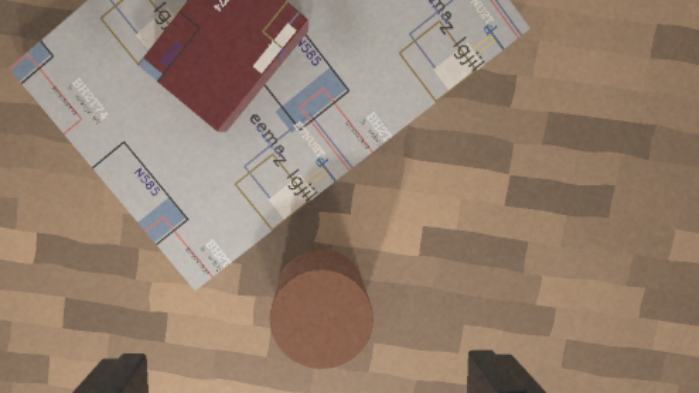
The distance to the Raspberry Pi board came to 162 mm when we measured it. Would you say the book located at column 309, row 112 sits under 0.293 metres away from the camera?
yep
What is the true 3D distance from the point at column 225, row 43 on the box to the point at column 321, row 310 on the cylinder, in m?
0.144 metres
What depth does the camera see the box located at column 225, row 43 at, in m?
0.211 metres
